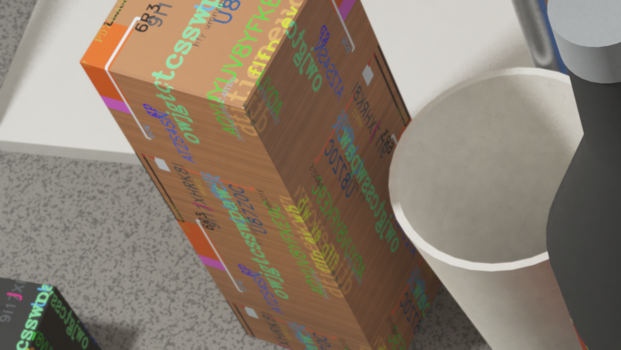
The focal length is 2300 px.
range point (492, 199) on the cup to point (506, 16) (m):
0.126
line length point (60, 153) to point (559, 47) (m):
0.447
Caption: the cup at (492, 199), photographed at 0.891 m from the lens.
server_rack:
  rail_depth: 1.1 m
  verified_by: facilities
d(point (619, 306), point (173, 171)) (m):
0.21
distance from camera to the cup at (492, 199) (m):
0.891
